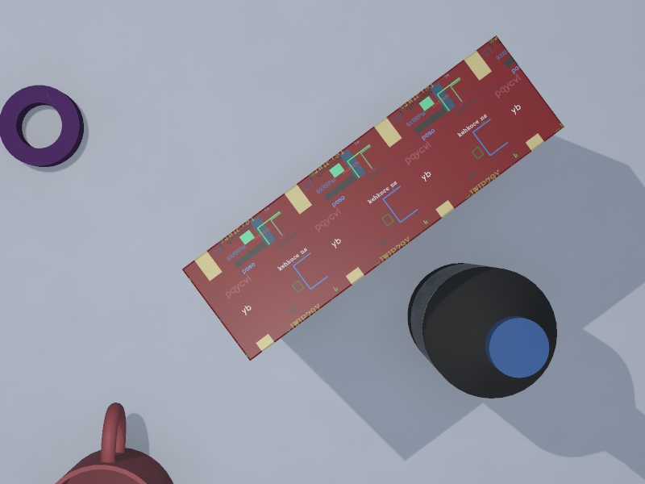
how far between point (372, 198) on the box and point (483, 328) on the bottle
They're about 93 millimetres apart.
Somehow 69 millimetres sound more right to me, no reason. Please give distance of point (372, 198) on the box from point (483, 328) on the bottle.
Somewhere around 93 millimetres.
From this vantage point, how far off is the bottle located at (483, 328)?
About 752 millimetres.
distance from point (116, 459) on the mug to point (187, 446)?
It's about 68 millimetres.
